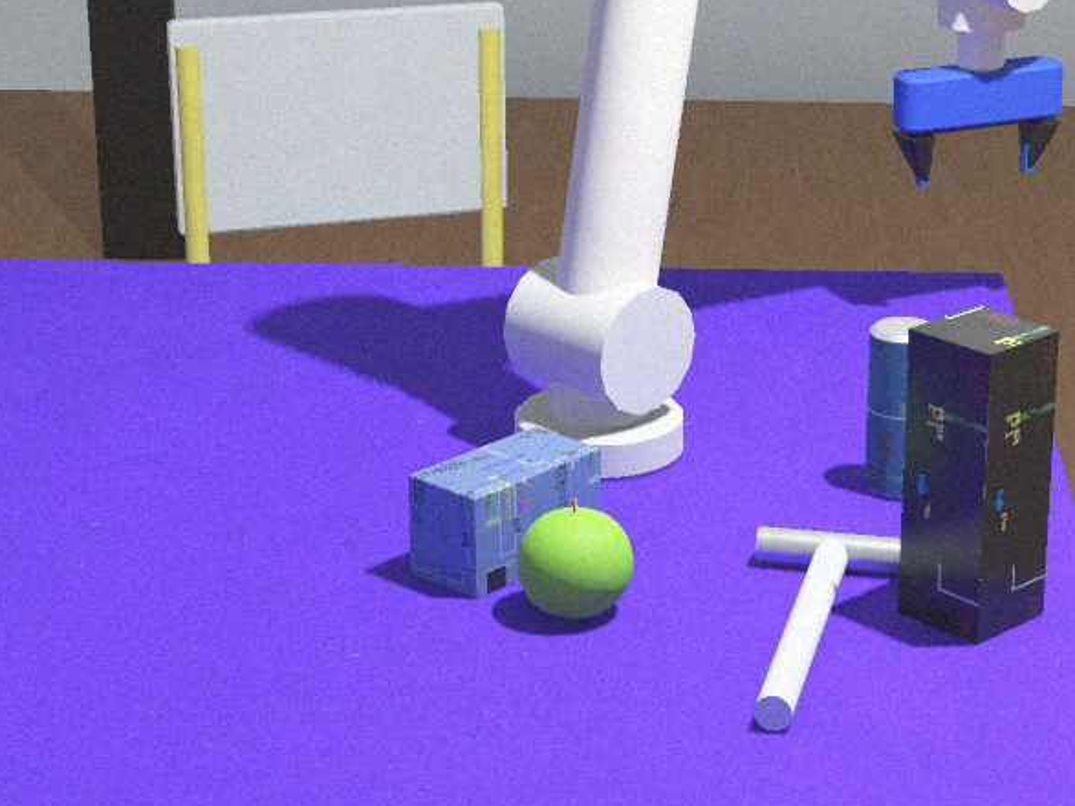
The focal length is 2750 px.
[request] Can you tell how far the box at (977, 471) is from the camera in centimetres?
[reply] 184 cm
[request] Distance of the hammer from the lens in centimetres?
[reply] 188 cm
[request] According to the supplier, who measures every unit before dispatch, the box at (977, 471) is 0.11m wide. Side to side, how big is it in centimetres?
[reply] 11 cm
